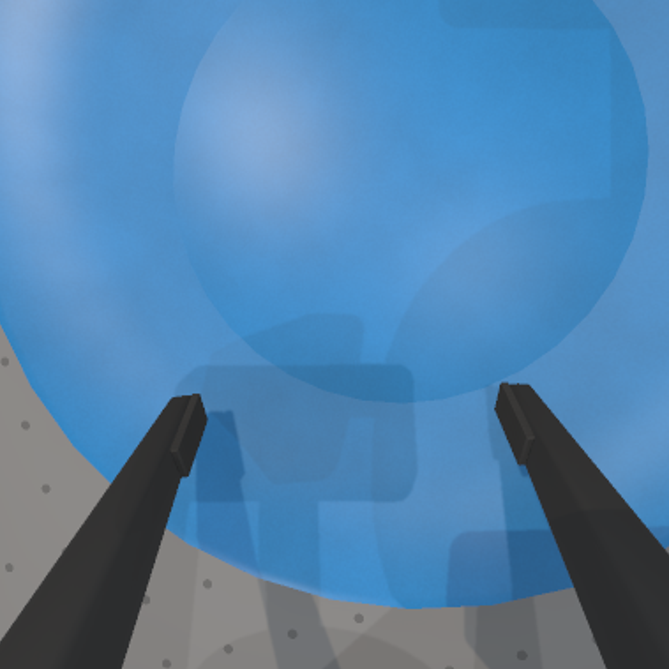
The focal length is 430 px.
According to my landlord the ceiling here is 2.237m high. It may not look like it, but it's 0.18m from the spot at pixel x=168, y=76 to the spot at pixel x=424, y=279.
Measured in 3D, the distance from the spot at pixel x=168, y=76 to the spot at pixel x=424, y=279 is 0.18m.
